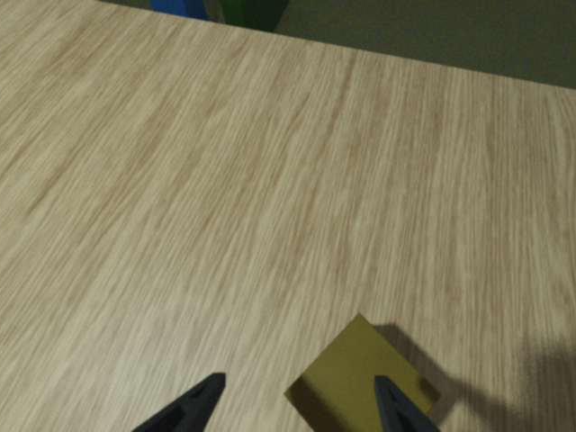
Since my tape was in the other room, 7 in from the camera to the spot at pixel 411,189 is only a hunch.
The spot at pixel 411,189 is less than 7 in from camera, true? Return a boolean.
False
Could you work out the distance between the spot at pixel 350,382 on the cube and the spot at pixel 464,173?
~8 in
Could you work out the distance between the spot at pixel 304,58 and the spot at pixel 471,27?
Roughly 69 in in a straight line.
